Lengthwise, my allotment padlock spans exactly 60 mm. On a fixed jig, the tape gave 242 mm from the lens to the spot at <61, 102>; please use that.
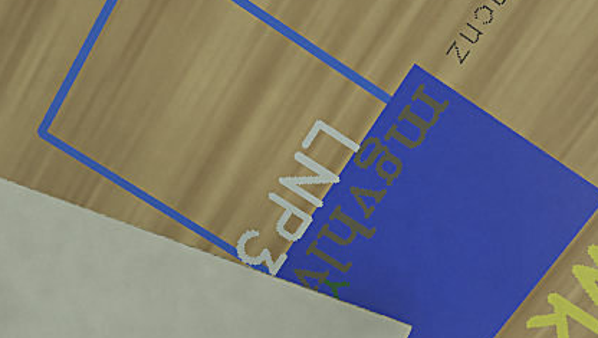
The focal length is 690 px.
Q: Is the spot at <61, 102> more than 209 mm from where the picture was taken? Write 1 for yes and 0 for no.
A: 1
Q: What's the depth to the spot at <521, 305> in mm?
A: 250 mm
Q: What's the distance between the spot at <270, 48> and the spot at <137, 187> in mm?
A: 68 mm
